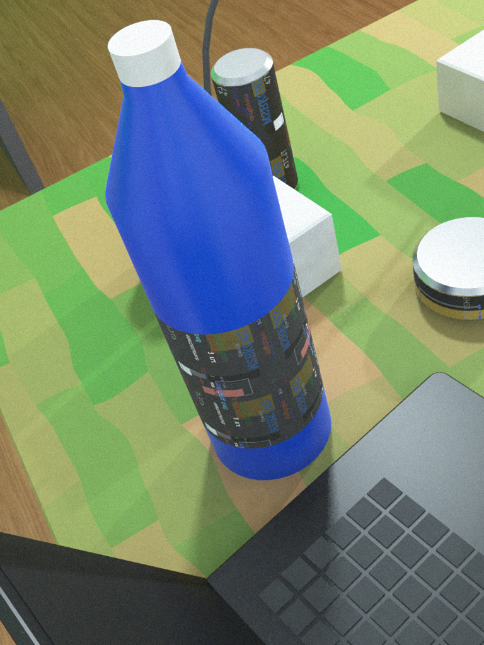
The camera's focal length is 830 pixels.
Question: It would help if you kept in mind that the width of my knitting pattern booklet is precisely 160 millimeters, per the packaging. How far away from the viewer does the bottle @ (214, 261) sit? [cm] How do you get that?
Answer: Real span ≈ 8.4 cm
Endpoints: (140, 280), (282, 218)
Span in pixels = √((282 − 140)² + (280 − 218)²) = 155 px
Depth = focal length × real span / span in pixels = 830 × 8.4 / 155 = 45.0 cm
